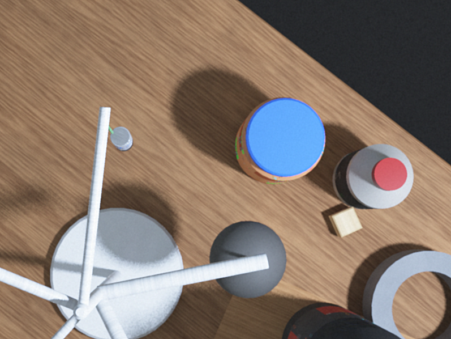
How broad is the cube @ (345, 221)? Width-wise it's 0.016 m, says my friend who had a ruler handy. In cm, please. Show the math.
Actual span ≈ 1.6 cm (given)
There's nothing to calculate: the width is 1.6 cm.
